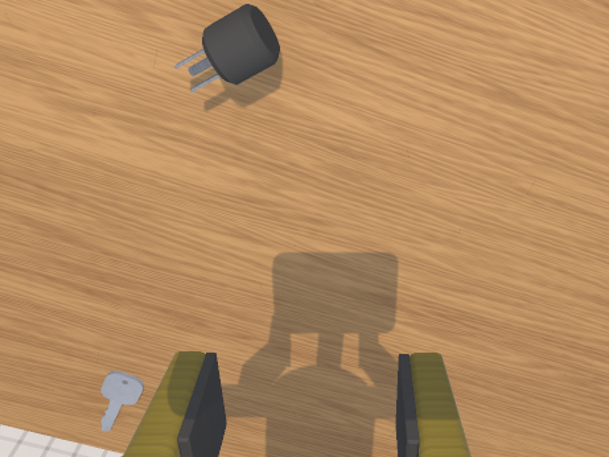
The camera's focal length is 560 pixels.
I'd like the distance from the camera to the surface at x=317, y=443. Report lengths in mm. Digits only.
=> 421
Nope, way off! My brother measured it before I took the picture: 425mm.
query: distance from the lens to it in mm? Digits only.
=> 425
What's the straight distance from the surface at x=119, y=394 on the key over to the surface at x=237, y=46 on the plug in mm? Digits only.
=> 274
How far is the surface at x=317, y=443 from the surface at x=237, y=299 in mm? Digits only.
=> 140
